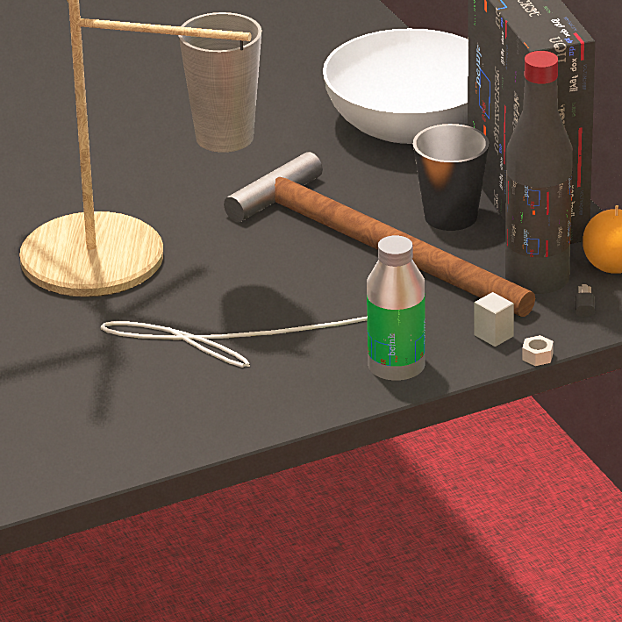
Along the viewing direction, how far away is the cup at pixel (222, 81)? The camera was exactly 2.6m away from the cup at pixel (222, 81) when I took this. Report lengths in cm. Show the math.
Depth = 260.0 cm (given)
Answer: 260.0 cm
